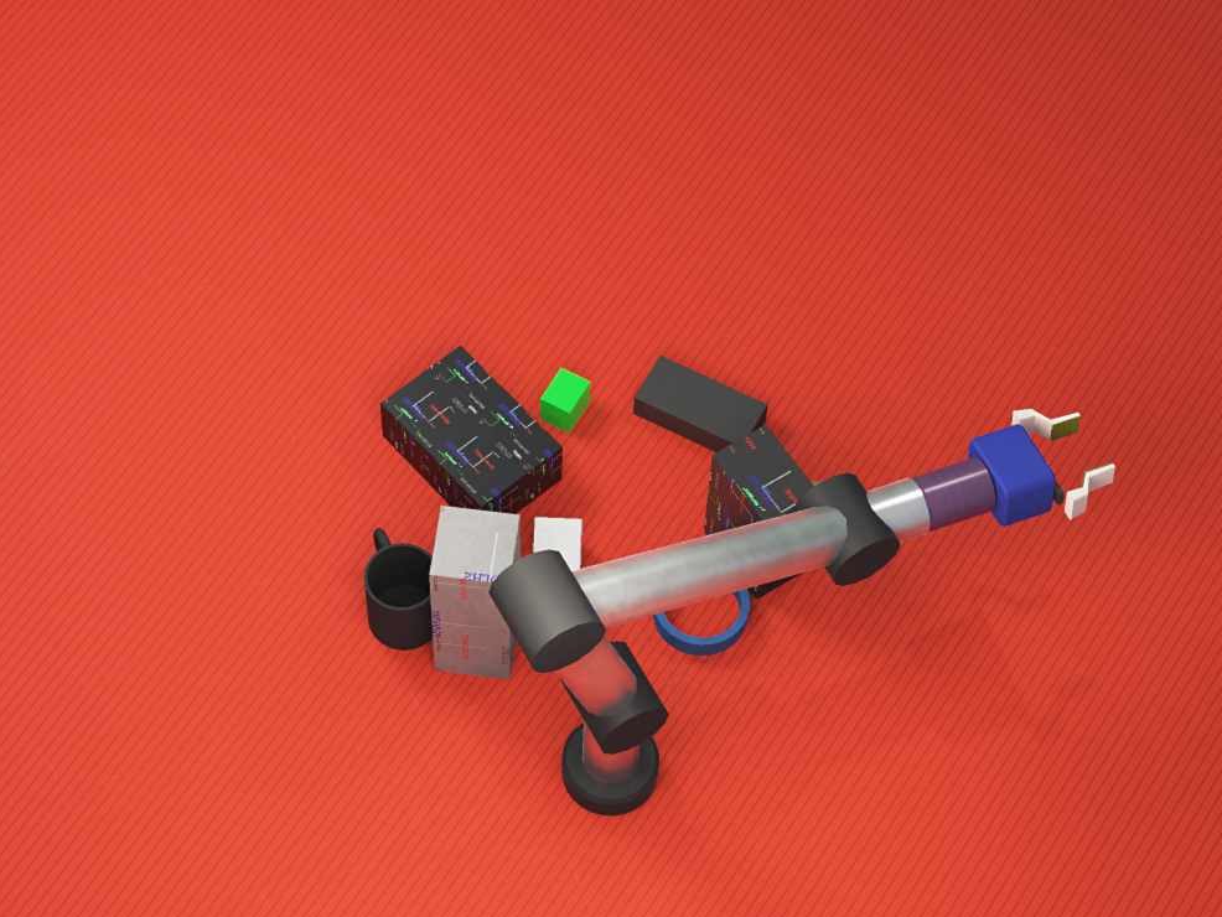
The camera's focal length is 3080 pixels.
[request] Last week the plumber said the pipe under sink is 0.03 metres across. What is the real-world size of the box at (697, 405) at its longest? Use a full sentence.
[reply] The overall length of the box at (697, 405) works out to 0.12 metres.
